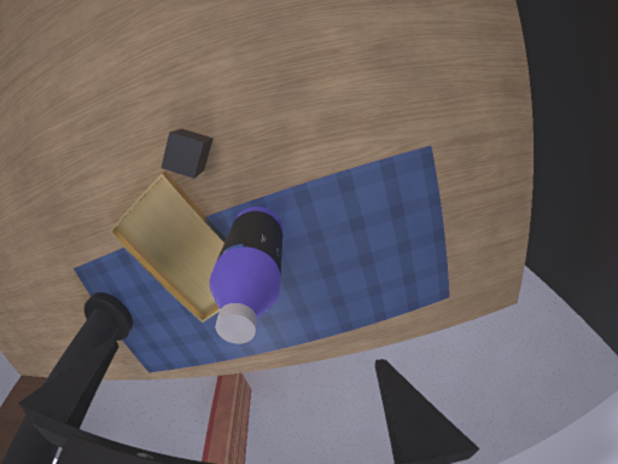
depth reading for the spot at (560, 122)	36.2 centimetres
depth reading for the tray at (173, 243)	37.3 centimetres
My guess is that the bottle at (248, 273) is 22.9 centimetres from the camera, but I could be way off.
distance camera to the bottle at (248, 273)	24.1 centimetres
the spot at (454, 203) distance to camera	37.6 centimetres
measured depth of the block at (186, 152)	29.2 centimetres
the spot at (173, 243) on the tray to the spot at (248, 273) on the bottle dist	18.6 centimetres
